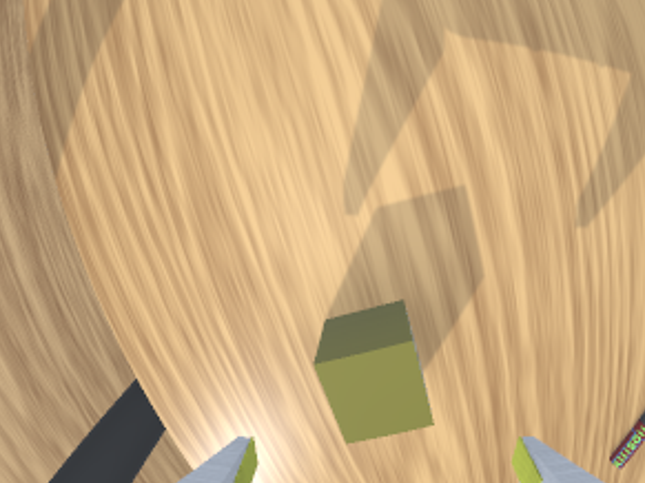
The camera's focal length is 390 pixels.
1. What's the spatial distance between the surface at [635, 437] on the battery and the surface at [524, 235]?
177 mm
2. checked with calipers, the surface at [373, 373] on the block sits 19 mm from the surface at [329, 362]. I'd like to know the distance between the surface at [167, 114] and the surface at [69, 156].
72 mm
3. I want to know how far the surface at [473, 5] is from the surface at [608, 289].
168 mm
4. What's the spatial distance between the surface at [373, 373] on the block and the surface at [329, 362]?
19 mm
